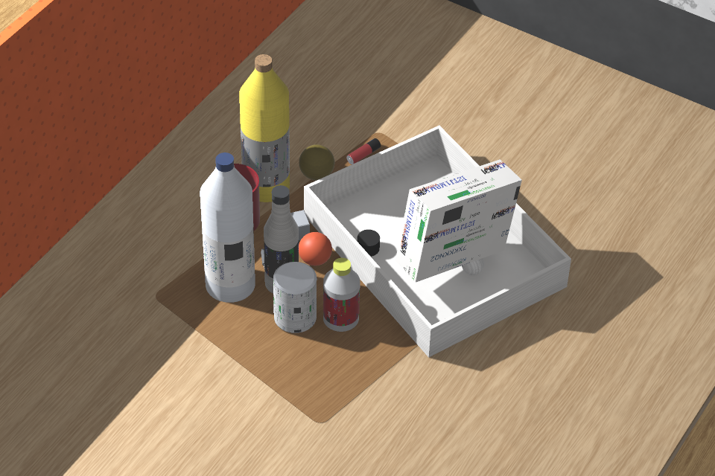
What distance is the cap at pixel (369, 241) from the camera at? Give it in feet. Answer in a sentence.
That's 10.9 feet.
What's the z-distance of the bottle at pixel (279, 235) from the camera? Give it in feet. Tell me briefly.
10.3 feet.
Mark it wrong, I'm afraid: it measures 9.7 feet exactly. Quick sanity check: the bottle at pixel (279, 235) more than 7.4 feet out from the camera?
yes
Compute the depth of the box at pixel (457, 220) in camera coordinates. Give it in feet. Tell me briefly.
Depth: 9.7 feet.
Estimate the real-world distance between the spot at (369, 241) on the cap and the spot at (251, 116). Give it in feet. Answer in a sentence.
I get 0.9 feet.
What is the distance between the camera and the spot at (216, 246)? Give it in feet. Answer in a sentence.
The camera is 9.7 feet from the spot at (216, 246).
